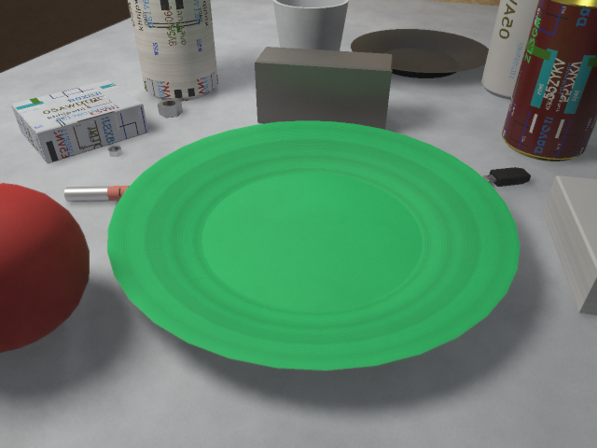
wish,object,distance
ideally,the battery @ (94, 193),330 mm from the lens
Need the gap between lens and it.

342 mm

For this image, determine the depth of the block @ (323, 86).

418 mm

